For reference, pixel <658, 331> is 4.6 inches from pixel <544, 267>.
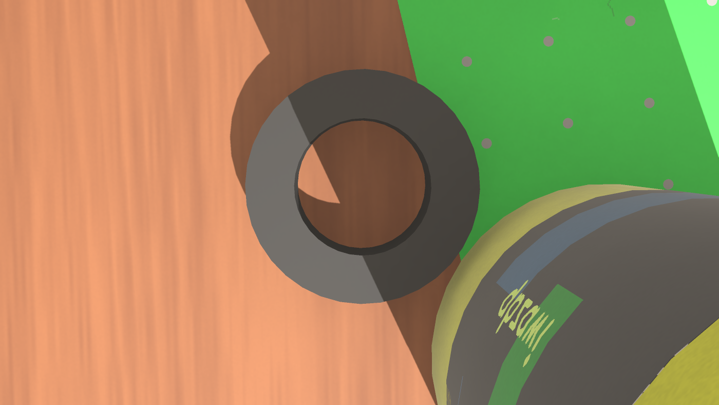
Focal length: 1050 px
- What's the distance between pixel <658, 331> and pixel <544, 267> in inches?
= 4.6
